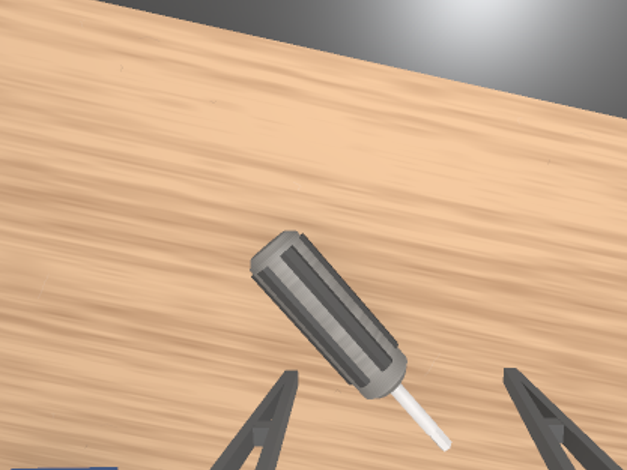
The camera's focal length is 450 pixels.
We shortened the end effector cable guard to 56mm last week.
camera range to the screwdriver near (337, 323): 161mm
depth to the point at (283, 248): 159mm
